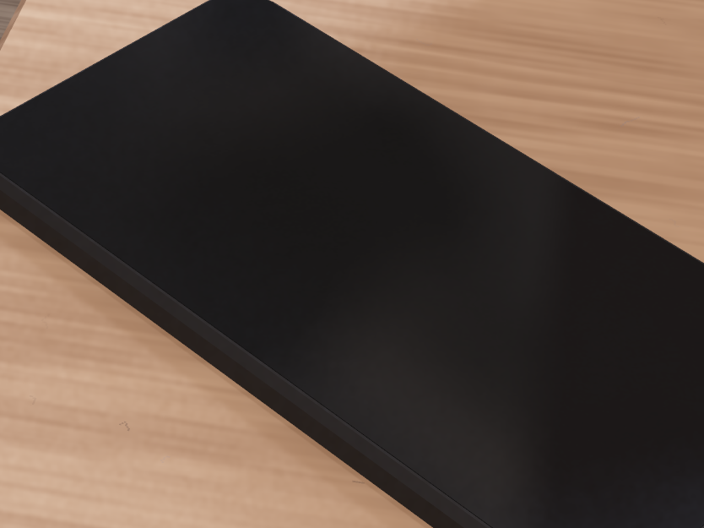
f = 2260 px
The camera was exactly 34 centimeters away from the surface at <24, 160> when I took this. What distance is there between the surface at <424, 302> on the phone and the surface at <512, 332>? From the surface at <424, 302> on the phone to the surface at <512, 332> it is 1.3 centimeters.
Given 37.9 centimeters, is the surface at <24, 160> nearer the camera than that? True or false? True.
